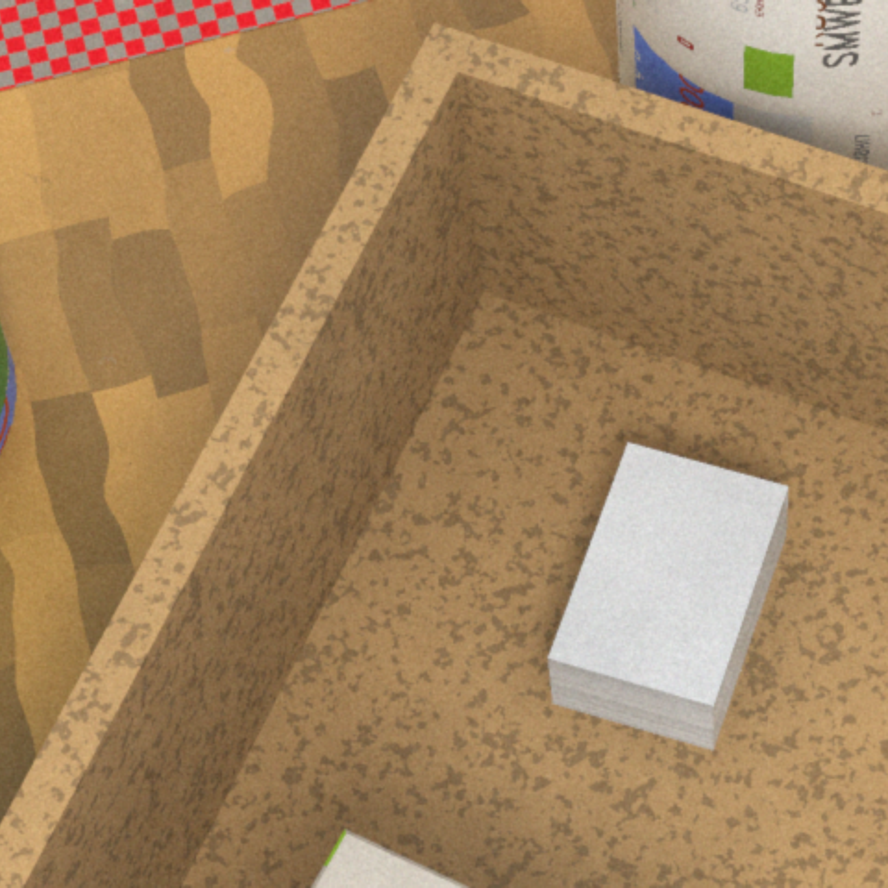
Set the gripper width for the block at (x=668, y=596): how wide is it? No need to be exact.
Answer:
Approximately 0.03 m.
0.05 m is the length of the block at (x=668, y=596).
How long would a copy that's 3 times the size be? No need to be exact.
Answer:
0.15 m.
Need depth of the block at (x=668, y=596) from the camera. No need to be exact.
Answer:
Approximately 0.58 m.
